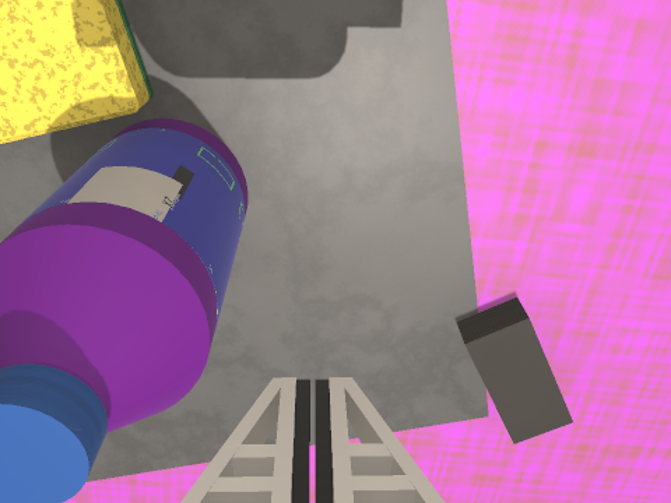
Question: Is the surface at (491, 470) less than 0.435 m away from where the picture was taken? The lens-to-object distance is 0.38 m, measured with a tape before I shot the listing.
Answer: Yep.

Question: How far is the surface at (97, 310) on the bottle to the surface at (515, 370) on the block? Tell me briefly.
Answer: It comes to 0.229 m.

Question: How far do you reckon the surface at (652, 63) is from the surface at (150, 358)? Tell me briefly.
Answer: 0.245 m

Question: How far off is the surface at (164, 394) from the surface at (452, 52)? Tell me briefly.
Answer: It comes to 0.186 m.

